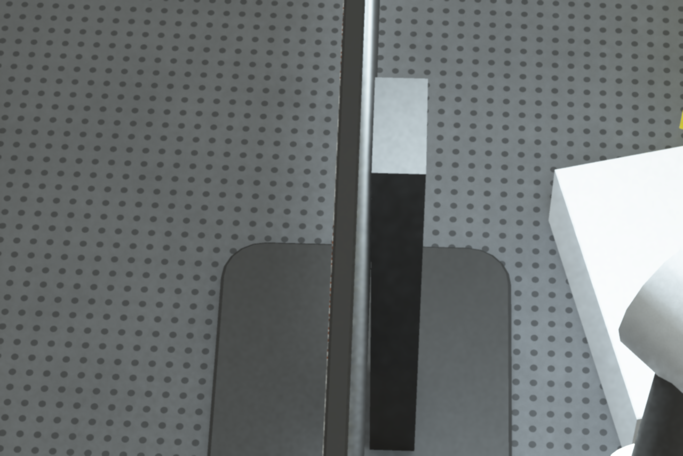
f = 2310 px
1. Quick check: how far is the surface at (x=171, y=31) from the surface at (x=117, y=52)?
1.5 inches
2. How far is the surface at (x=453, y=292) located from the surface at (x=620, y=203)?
4.3 inches
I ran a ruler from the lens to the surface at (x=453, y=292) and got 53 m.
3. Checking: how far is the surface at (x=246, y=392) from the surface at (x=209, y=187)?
5.9 inches
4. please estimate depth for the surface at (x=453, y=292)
It looks closer to 53 inches, so I'd double-check that 53 m.
